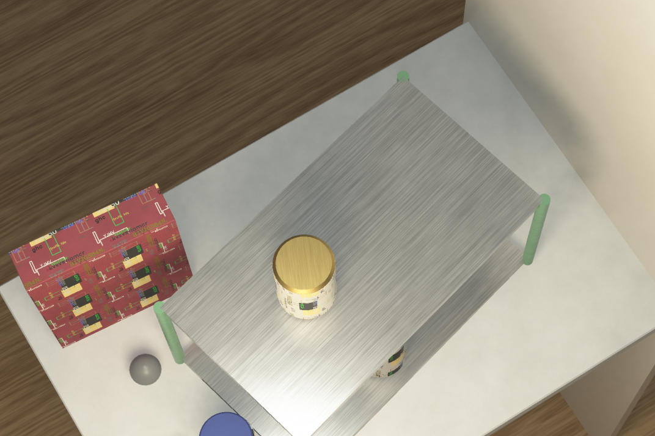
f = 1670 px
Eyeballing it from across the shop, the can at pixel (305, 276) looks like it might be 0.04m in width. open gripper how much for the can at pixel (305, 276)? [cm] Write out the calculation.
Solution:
Distance from the camera ≈ 195.4 cm
Edge pixels: (274, 278), (335, 275)
Span in pixels = sqrt((335 - 274)^2 + (278 - 275)^2) = 61 px
True span = distance from the camera * span in pixels / focal length = 195.4 * 61 / 1670 = 7.1 cm
